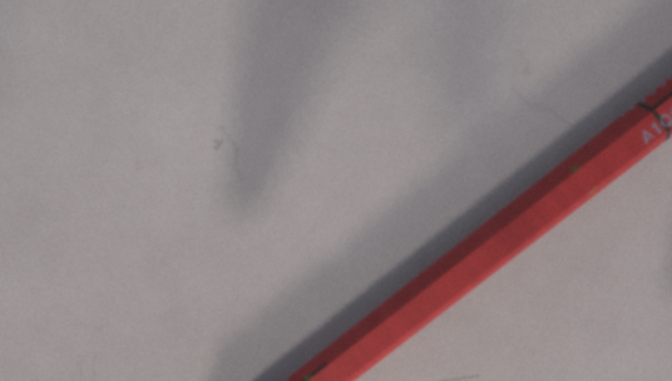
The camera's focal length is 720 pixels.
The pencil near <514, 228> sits 11.8 centimeters from the camera.
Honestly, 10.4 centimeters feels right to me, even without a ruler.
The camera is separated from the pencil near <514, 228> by 11.8 centimeters.
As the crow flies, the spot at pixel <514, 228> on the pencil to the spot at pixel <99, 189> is 7.2 centimeters.
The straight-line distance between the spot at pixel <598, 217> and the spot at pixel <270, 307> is 5.8 centimeters.
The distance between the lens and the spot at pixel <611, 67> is 12.2 centimeters.
